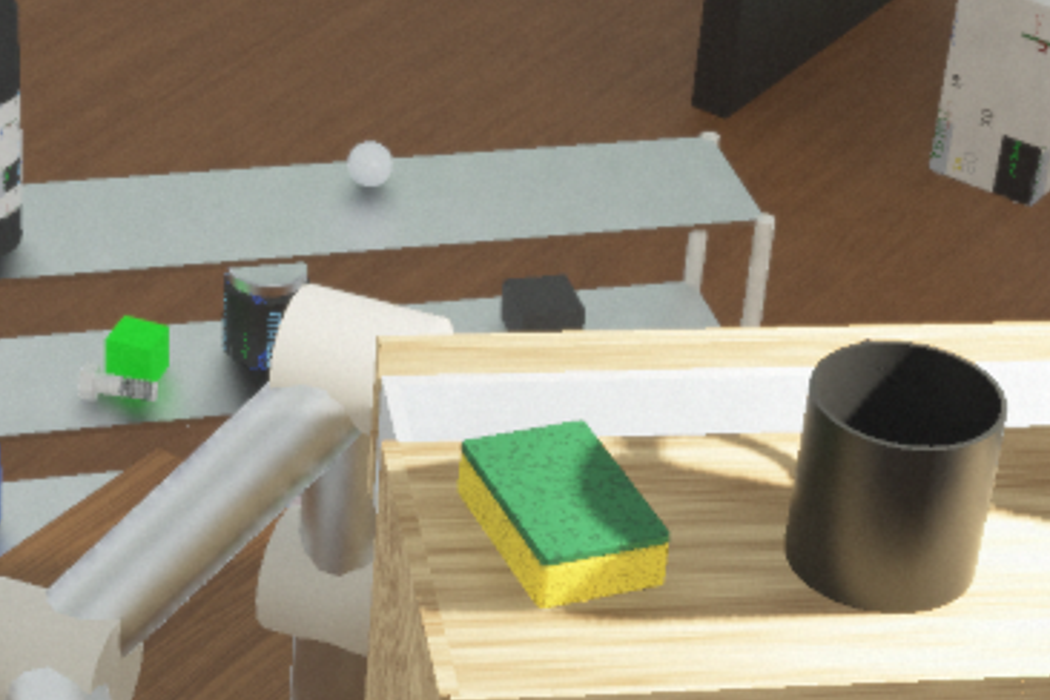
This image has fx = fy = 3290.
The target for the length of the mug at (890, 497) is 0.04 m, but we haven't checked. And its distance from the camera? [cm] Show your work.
Real span ≈ 12.9 cm
Edges: (865, 610), (918, 345)
Span in pixels = sqrt((918 - 865)^2 + (610 - 345)^2) = 270 px
Distance from the camera = focal length * real span / span in pixels = 3290 * 12.9 / 270 = 157.2 cm
